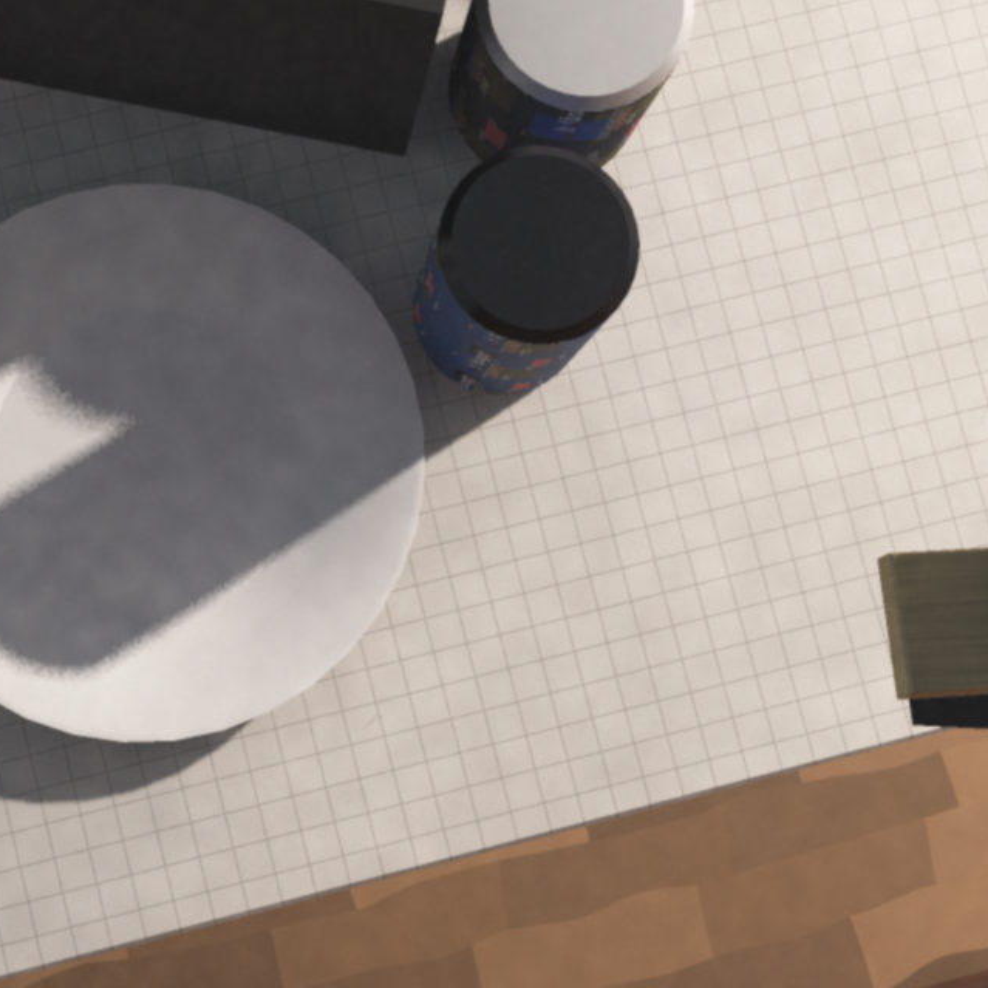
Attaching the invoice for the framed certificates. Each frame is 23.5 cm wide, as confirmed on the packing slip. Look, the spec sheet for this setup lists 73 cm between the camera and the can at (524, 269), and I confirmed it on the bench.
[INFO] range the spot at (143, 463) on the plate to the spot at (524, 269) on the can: 19.4 cm
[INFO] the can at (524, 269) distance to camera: 73 cm
